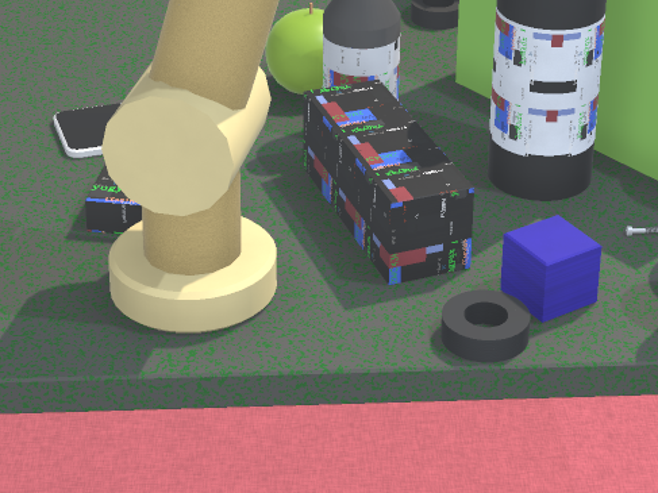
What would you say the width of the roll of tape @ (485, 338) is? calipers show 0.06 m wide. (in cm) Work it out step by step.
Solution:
Real span ≈ 6.0 cm (your figure)
Answer: 6.0 cm
